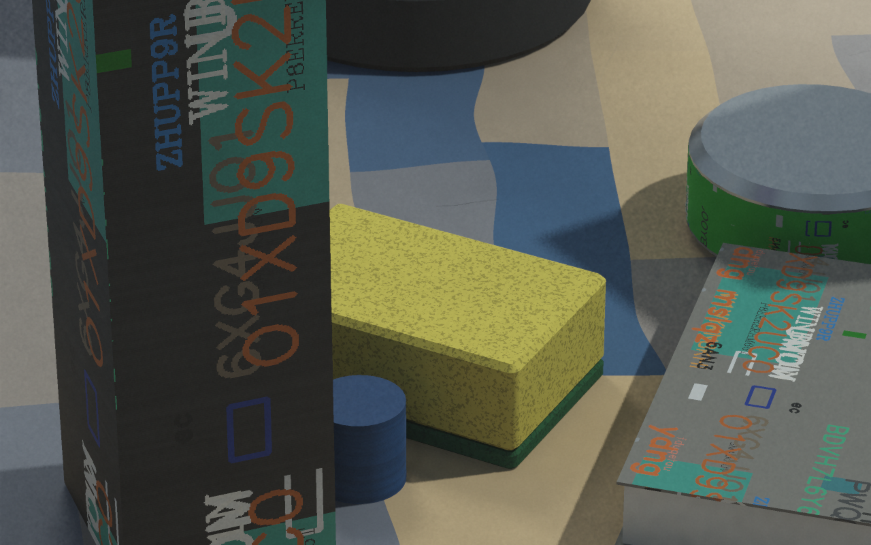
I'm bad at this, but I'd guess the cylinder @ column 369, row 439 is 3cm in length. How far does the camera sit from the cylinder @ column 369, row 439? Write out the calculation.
True span ~ 3.8 cm
Endpoints: (369, 376), (371, 502)
Apparent span = sqrt((371 - 369)**2 + (502 - 376)**2) = 126 px
Focal length ~ 3480 px
Depth = focal length * true span / apparent span = 3480 * 3.8 / 126 = 105.0 cm
